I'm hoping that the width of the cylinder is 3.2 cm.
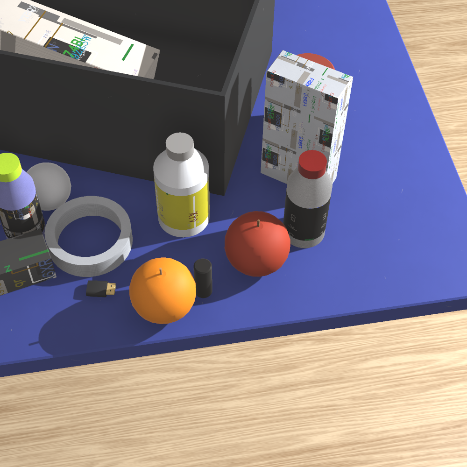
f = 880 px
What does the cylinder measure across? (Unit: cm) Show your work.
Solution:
Depth ≈ 95.0 cm
Edge pixels: (194, 278), (212, 277)
Apparent size = √((212 − 194)² + (278 − 277)²) = 18 px
Physical size = depth × apparent size ÷ focal length = 95.0 × 18 ÷ 880 = 1.9 cm
